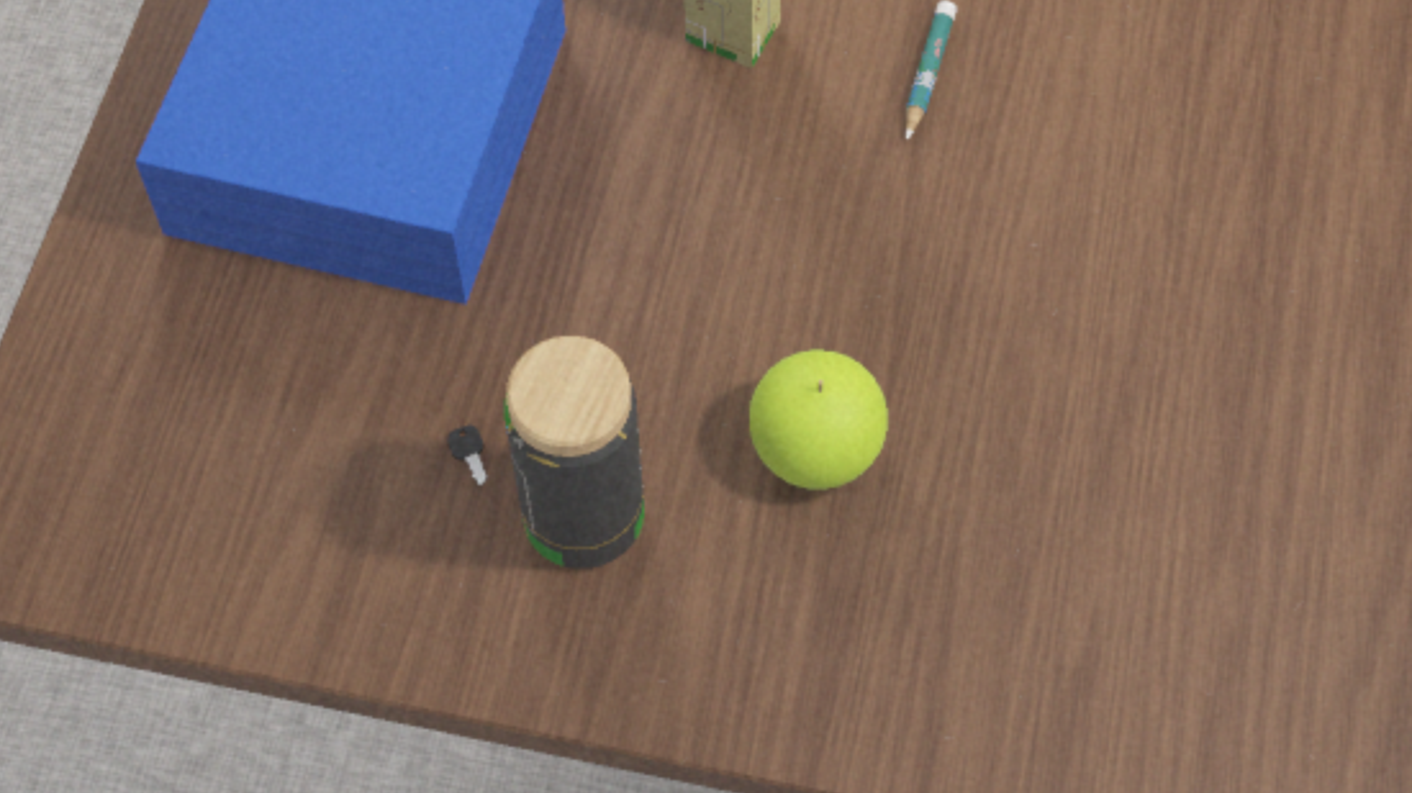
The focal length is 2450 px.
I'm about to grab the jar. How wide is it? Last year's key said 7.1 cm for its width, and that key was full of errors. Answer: 6.4 cm.
